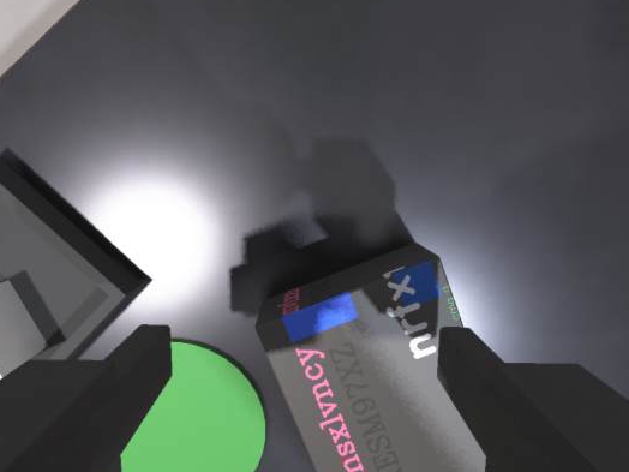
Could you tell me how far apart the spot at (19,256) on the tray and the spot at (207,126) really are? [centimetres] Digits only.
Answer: 10.2
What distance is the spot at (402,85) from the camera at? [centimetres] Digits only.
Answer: 21
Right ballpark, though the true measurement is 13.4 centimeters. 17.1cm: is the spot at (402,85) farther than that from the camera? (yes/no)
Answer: No
